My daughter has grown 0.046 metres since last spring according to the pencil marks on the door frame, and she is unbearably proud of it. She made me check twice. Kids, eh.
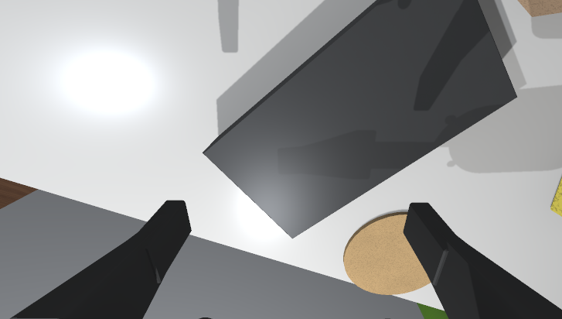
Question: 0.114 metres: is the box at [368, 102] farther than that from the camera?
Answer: Yes.

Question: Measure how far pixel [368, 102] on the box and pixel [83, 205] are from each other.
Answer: About 0.763 metres, straight-line.

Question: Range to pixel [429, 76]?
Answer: I'd estimate 0.126 metres.

